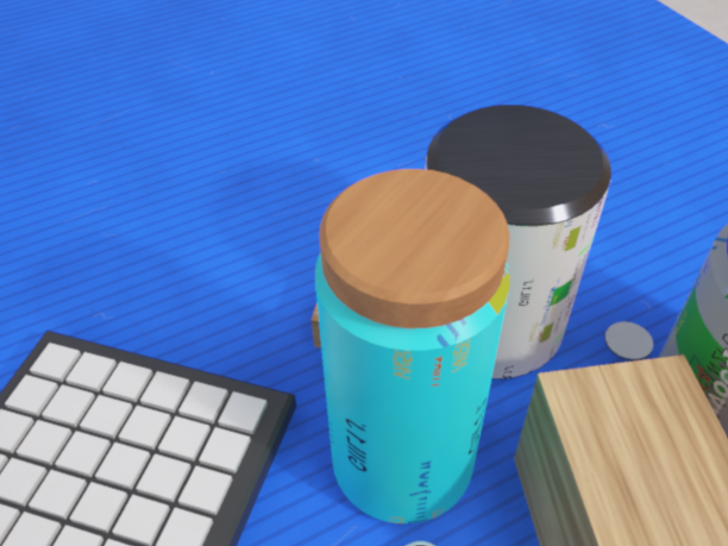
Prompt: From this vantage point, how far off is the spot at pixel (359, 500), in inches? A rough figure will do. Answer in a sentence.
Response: The depth is 12 inches.

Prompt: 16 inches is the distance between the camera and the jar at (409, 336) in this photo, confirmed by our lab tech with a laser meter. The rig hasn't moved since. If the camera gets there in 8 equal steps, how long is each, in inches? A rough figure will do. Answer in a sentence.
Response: That comes to 2 inches.

